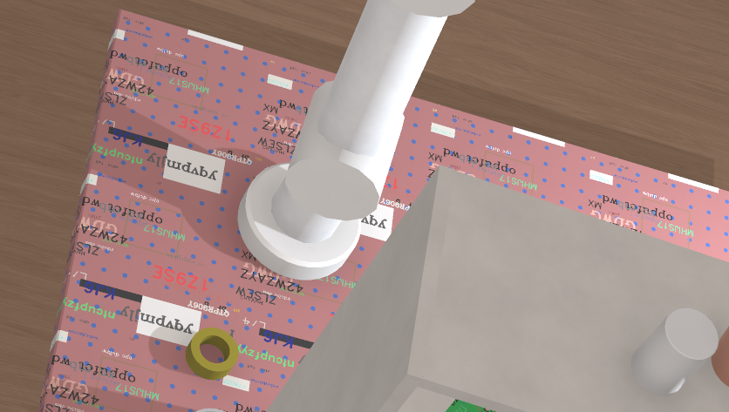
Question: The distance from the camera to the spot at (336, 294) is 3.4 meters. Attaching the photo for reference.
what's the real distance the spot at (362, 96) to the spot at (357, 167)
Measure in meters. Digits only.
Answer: 0.11

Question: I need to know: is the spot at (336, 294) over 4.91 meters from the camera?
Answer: No

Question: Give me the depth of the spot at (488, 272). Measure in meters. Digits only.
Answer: 2.73

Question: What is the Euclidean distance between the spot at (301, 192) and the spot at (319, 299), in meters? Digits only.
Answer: 0.19

